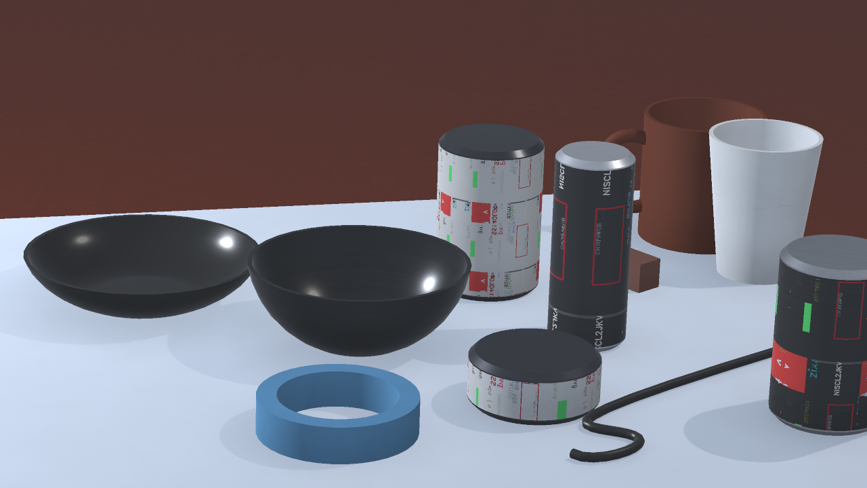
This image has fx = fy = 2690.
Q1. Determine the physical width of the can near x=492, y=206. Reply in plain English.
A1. The can near x=492, y=206 has a width of 7 centimeters.

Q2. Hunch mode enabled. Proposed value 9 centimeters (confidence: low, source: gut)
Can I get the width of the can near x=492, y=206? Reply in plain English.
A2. The width across the can near x=492, y=206 works out to 7 centimeters.

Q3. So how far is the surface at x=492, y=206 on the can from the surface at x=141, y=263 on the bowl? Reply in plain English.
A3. The vector from the surface at x=492, y=206 on the can to the surface at x=141, y=263 on the bowl has a length of 26 centimeters.

